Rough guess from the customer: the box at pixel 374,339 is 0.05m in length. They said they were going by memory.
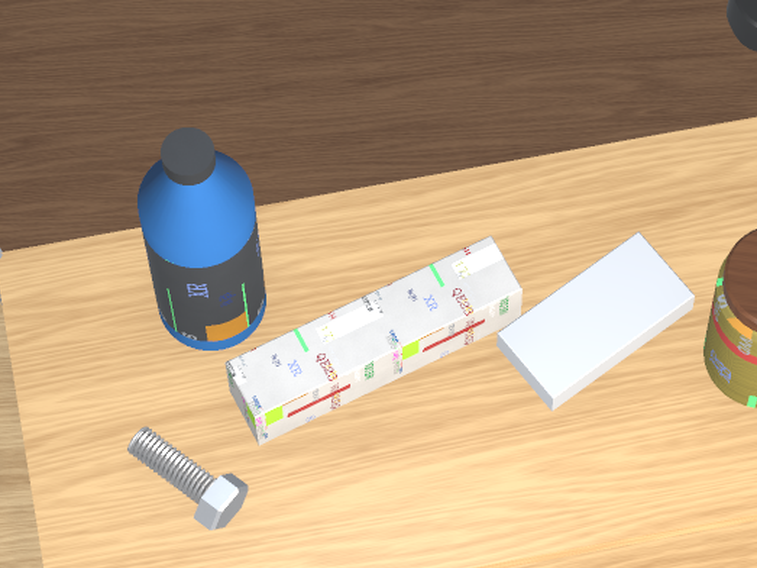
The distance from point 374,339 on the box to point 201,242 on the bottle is 0.14m.
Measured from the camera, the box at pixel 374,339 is 1.89m away.
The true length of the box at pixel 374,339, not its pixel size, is 0.18m.
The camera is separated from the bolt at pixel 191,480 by 1.88m.
